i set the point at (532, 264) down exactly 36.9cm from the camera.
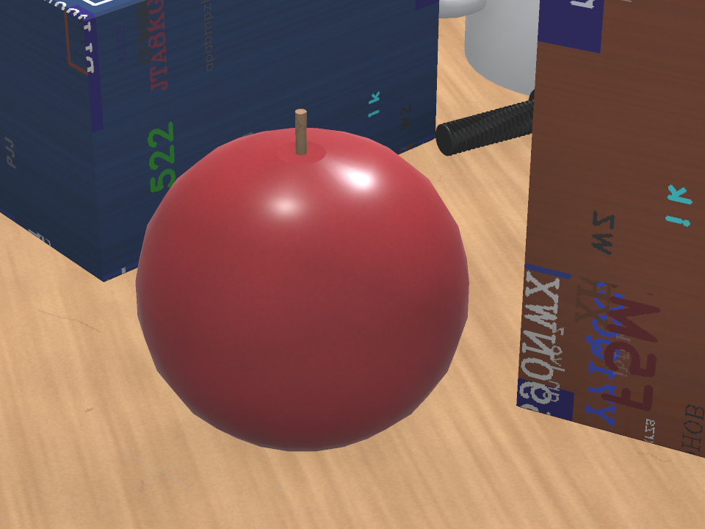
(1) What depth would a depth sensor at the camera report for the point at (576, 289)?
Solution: 36.7cm
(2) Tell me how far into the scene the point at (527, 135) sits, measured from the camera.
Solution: 48.5cm
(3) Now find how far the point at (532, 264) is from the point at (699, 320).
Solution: 3.3cm
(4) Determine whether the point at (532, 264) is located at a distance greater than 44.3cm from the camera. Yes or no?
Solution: no
